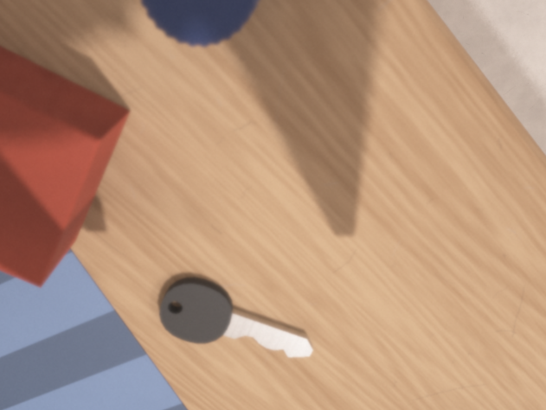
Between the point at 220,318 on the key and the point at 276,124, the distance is 0.06 meters.
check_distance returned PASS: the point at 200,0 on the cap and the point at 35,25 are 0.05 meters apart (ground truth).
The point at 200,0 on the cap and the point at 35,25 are 0.05 meters apart.
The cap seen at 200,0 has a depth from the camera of 0.09 meters.
